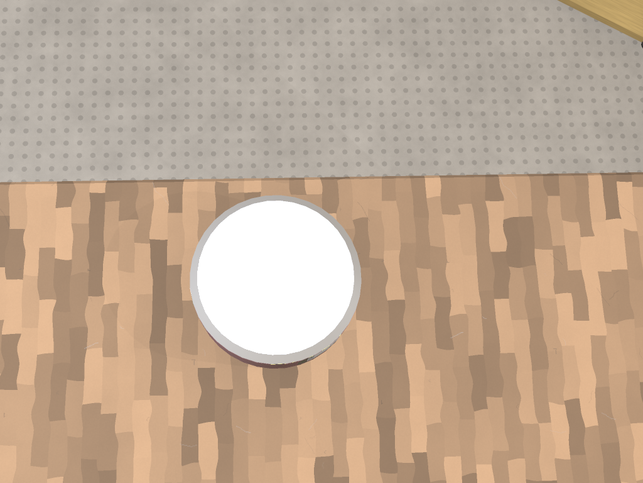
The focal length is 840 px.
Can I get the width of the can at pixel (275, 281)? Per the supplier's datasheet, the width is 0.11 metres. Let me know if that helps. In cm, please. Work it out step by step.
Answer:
Physical size ≈ 11.0 cm, as given
There's nothing to calculate: the width is 11.0 cm.
